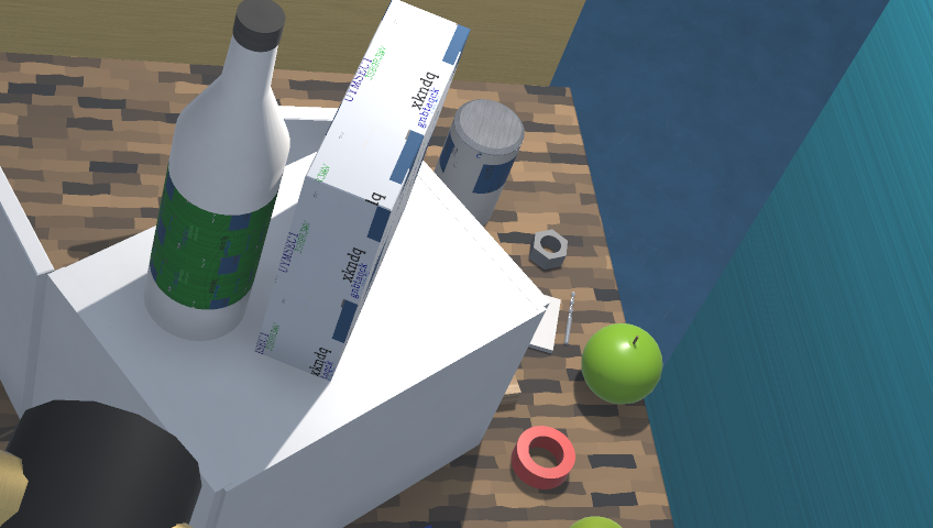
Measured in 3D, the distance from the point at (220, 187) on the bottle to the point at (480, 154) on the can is 0.48m.
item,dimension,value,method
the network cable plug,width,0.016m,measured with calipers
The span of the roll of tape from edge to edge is 0.05m.
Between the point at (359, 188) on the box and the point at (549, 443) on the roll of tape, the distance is 0.48m.
